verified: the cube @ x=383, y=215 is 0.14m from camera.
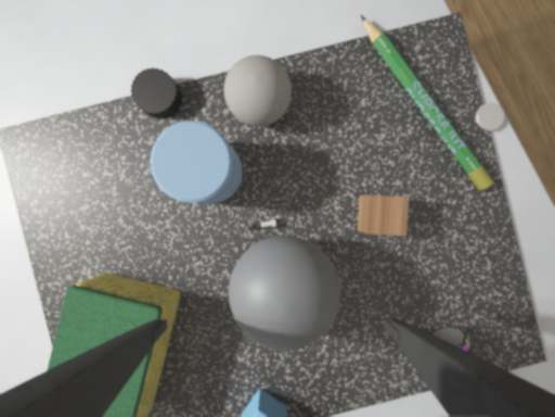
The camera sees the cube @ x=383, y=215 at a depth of 0.14m.
